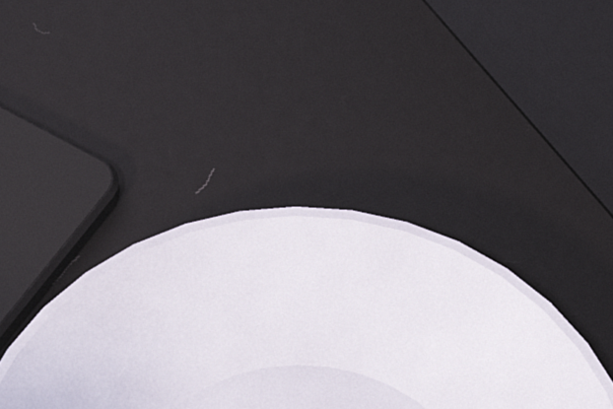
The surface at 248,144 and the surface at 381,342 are 8 centimeters apart.
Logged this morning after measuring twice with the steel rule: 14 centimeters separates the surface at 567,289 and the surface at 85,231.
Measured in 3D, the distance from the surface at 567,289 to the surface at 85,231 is 14 centimeters.
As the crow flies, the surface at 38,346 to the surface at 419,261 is 11 centimeters.
